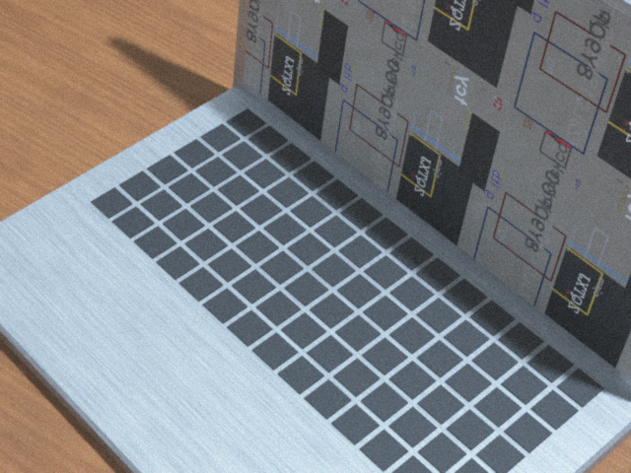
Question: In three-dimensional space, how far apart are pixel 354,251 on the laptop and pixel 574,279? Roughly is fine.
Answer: 12 centimeters.

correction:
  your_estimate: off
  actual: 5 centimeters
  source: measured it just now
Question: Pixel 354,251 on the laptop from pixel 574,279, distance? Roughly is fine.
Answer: 5 centimeters.

